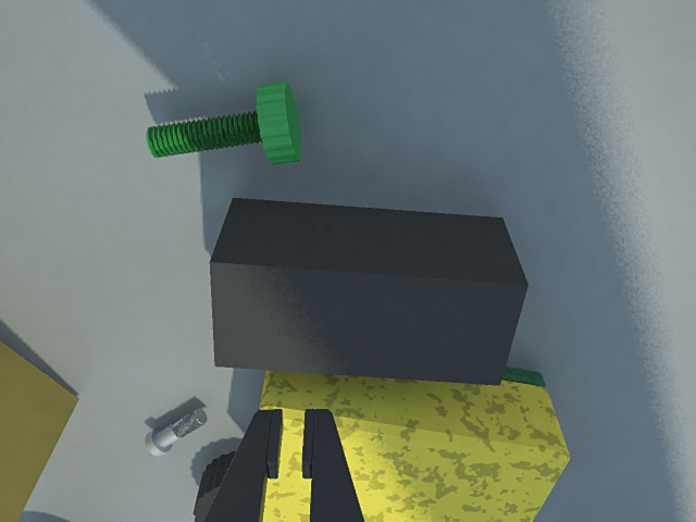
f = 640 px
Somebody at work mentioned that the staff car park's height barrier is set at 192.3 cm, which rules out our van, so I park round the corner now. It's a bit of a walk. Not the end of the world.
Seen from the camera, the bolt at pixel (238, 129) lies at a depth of 15.5 cm.
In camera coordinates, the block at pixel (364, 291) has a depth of 15.5 cm.
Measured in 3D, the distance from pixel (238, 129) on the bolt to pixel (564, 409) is 14.7 cm.
